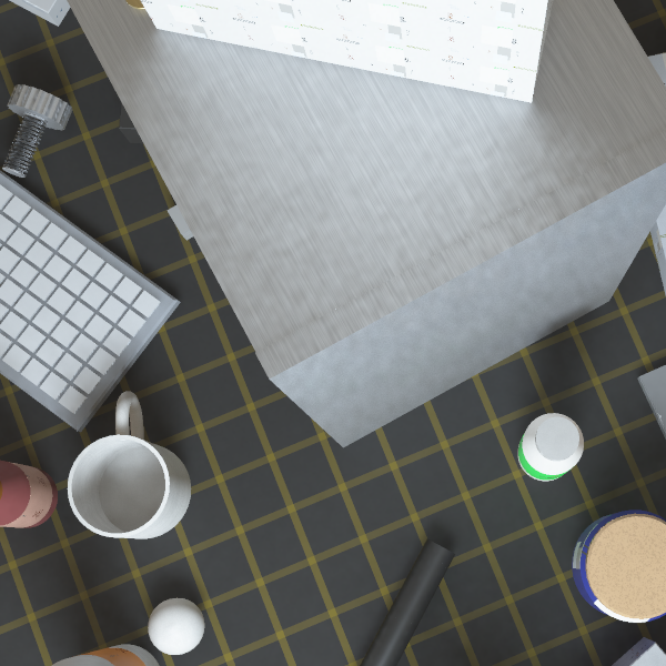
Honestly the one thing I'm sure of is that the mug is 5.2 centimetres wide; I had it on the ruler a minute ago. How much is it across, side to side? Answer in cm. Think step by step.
Actual span ≈ 5.2 cm, as given
There's nothing to calculate: the width is 5.2 cm.
